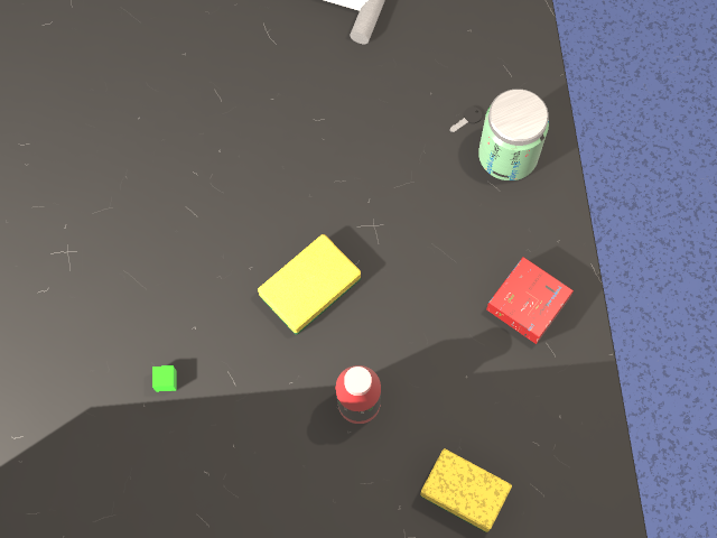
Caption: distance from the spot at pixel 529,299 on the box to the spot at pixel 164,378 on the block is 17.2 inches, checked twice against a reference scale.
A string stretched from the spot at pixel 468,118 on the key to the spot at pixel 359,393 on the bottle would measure 16.6 inches.
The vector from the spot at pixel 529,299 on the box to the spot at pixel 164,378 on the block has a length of 17.2 inches.
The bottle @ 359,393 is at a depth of 45.5 inches.
